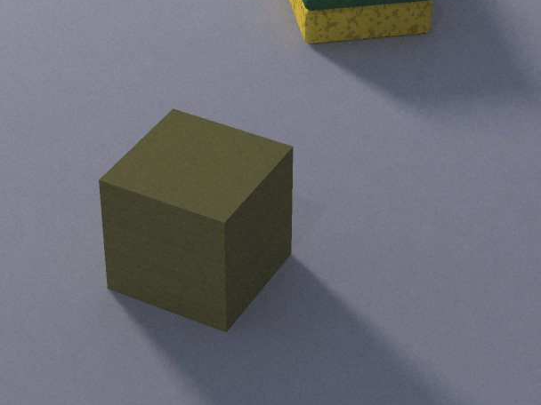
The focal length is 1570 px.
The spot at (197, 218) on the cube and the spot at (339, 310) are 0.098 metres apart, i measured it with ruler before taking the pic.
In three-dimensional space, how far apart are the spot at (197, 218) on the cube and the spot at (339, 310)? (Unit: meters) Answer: 0.098
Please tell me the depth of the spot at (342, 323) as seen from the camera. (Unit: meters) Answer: 0.788
